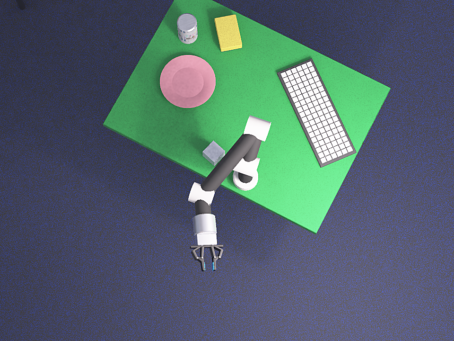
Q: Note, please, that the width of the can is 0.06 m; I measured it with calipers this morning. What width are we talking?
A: 0.06 m
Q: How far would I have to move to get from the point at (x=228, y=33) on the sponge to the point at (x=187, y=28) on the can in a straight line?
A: 0.15 m
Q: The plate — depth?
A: 3.68 m
